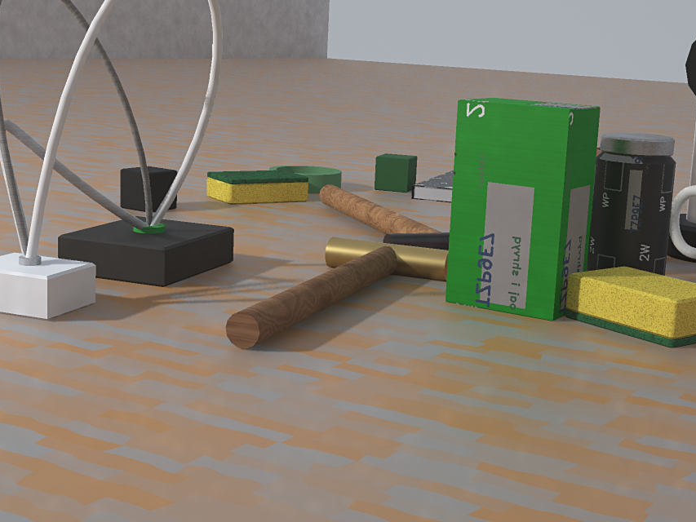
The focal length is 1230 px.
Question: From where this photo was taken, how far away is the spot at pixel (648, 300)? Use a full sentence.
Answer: The range from the camera to the spot at pixel (648, 300) is 87.8 centimeters.

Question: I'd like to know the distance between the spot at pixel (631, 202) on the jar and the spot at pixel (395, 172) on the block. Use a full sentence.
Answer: Taking depth into account, the spot at pixel (631, 202) on the jar and the spot at pixel (395, 172) on the block are 62.3 centimeters apart.

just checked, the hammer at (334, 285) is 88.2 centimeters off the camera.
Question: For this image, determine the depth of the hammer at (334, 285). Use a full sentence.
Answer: Relative to the camera, the hammer at (334, 285) sits at a depth of 88.2 centimeters.

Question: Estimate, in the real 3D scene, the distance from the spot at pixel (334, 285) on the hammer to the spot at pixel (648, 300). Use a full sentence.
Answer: Taking depth into account, the spot at pixel (334, 285) on the hammer and the spot at pixel (648, 300) are 22 centimeters apart.

